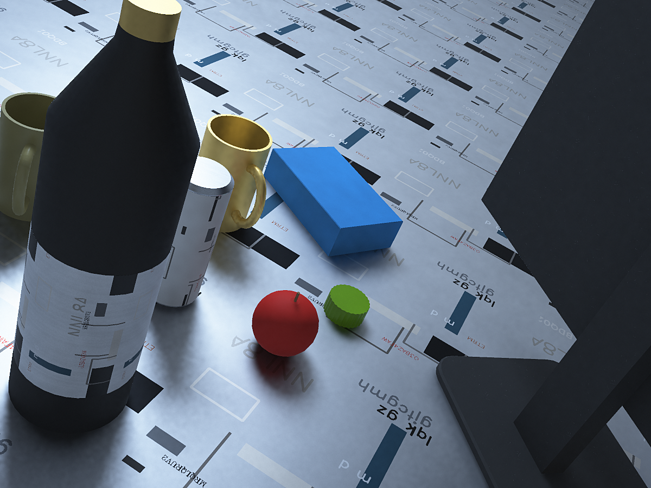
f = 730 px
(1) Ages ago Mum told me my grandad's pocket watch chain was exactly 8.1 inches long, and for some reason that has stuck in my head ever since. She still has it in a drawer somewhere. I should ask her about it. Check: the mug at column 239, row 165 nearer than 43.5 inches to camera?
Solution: yes
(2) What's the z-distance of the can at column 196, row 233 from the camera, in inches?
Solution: 24 inches
